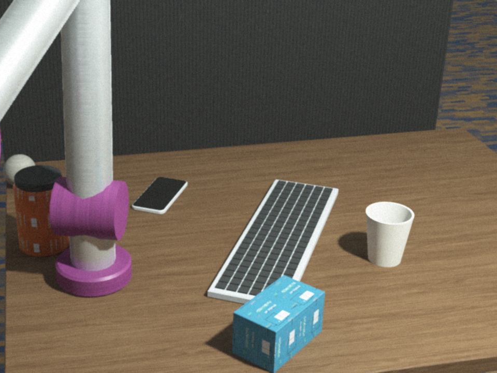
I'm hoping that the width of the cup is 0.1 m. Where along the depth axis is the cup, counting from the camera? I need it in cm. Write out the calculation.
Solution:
True span ≈ 6.7 cm
Opposite edges: (367, 234), (408, 234)
Span in pixels = 408 - 367 = 41 px
Focal length ≈ 820 px
Depth = focal length * true span / span in pixels = 820 * 6.7 / 41 = 134.0 cm
